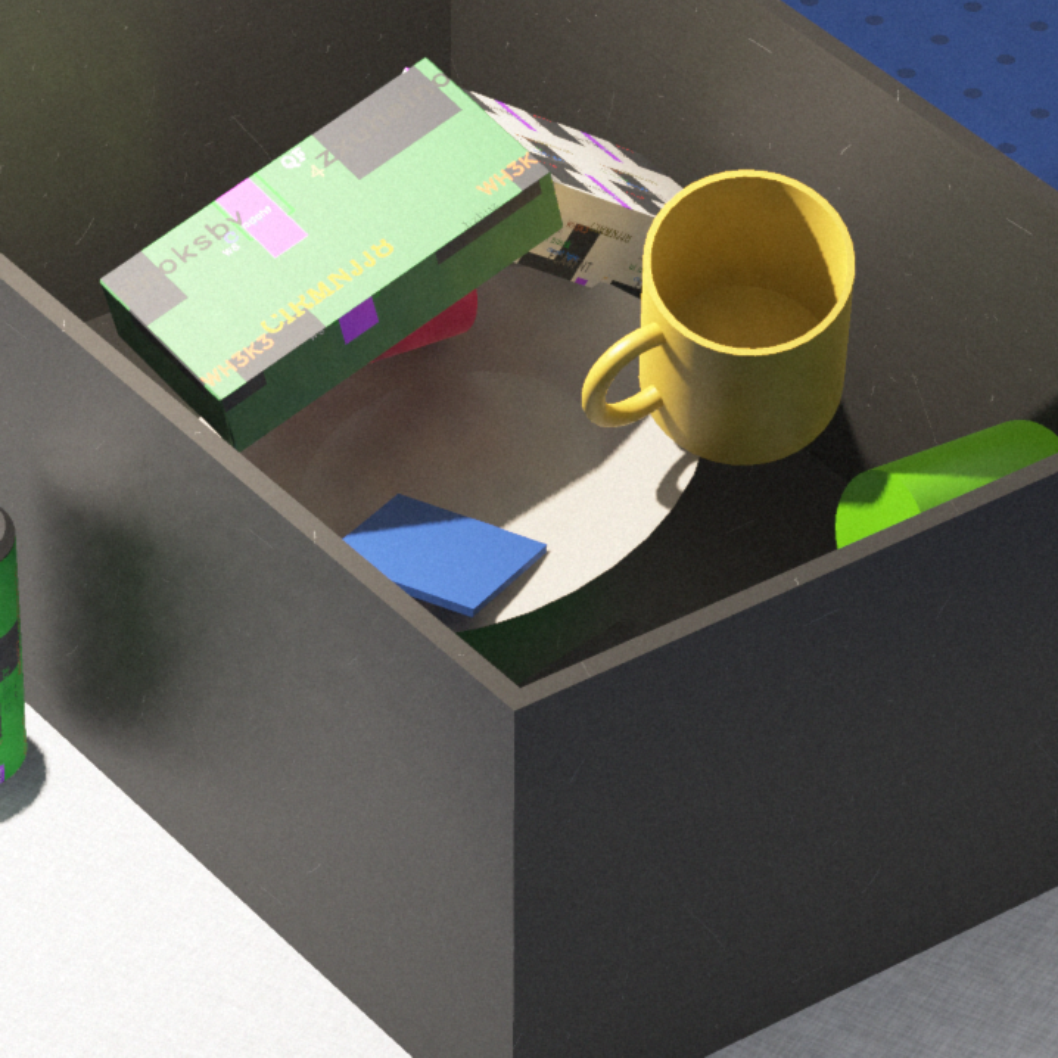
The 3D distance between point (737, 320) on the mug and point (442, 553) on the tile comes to 0.17m.
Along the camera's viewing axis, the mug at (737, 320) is 2.69m out.
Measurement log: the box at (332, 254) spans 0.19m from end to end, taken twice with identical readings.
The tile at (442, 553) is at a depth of 2.8m.
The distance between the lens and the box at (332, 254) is 2.79m.
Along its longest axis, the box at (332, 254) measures 0.19m.
